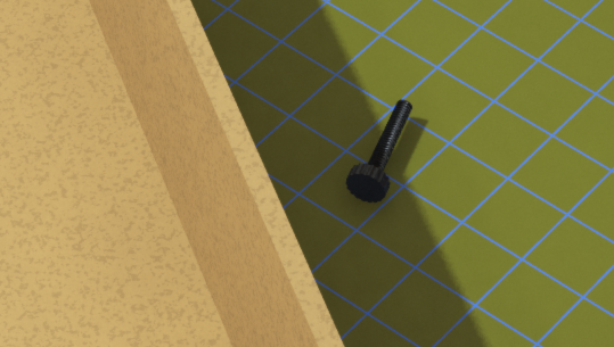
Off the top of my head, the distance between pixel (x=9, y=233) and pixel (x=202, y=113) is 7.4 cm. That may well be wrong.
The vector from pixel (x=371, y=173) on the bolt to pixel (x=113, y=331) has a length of 6.9 cm.
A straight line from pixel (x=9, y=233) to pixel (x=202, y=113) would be 7.8 cm long.
